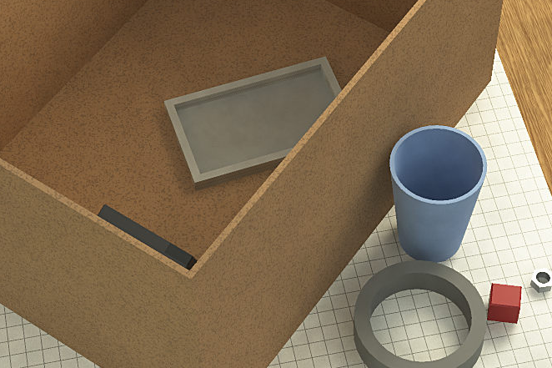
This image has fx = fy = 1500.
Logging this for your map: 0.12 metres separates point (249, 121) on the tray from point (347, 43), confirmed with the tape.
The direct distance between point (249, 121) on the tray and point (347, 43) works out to 0.12 metres.
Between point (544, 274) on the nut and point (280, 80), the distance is 0.282 metres.
